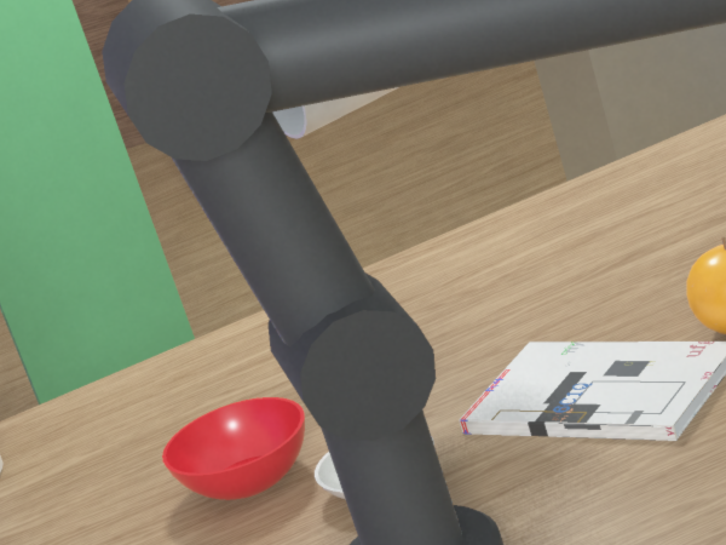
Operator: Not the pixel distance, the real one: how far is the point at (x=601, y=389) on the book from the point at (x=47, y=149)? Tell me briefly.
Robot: It's about 1279 millimetres.
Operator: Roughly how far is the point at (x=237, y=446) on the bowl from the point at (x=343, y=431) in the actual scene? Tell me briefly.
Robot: It's about 369 millimetres.
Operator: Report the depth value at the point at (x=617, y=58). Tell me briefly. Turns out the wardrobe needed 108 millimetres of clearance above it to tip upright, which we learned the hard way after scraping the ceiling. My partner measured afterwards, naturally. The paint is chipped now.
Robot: Its depth is about 2936 millimetres.
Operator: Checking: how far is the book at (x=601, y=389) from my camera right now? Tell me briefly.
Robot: Maybe 1460 millimetres.
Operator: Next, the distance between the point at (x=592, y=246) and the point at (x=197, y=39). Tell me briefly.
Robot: About 715 millimetres apart.
